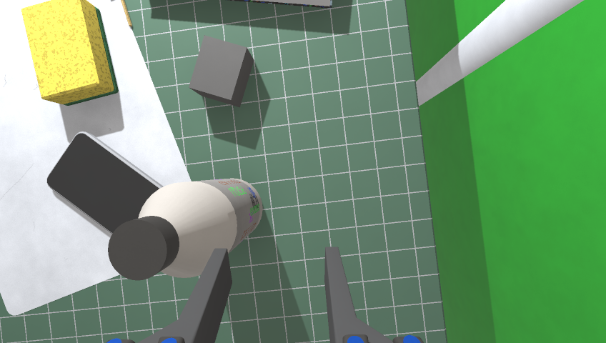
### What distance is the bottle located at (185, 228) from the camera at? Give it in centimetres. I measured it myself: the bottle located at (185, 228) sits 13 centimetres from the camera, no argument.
13 centimetres

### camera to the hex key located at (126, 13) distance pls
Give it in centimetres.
24.3 centimetres

